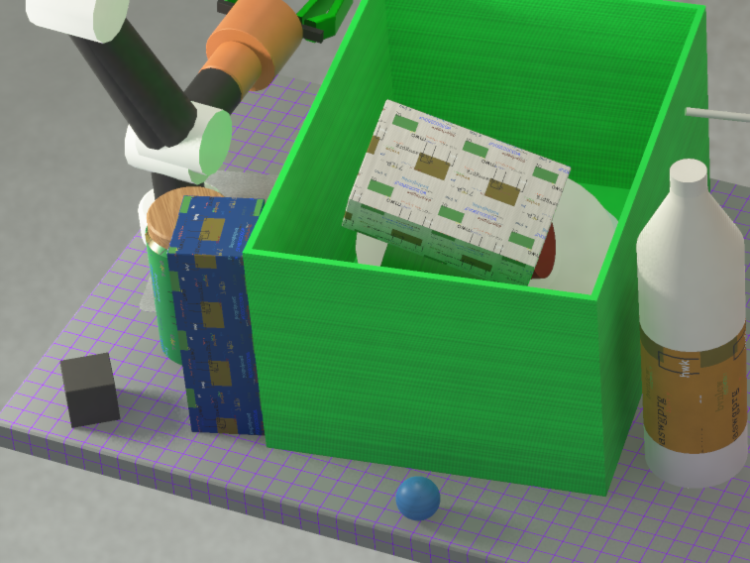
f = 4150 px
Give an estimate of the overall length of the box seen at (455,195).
About 0.16 m.
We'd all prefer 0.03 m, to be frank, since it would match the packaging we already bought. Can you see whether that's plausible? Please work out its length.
About 0.16 m.
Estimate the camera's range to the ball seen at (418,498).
About 3.46 m.
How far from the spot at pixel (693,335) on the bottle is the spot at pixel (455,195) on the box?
About 0.23 m.
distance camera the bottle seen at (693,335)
About 3.39 m.
